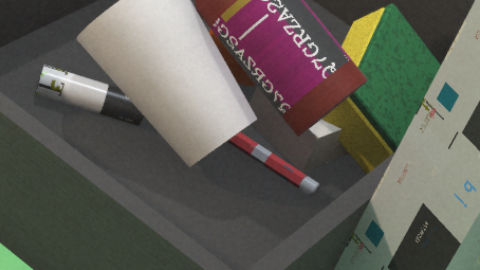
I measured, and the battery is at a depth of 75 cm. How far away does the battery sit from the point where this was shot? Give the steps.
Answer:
Depth = 75.0 cm (given)
So the depth is 75.0 cm.
